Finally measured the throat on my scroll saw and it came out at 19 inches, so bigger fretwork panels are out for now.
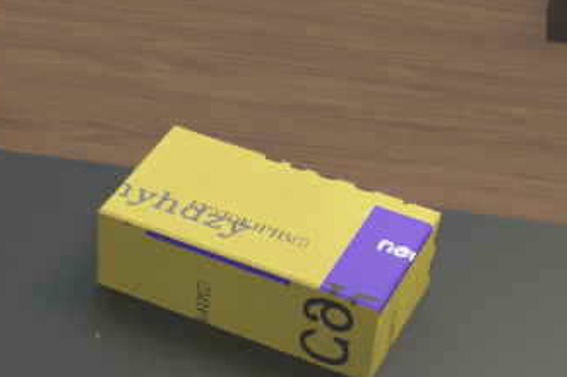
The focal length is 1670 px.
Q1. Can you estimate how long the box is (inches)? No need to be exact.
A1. The span of the box along its longest direction is 3 inches.

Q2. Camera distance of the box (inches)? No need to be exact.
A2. The box has a depth from the camera of 17 inches.

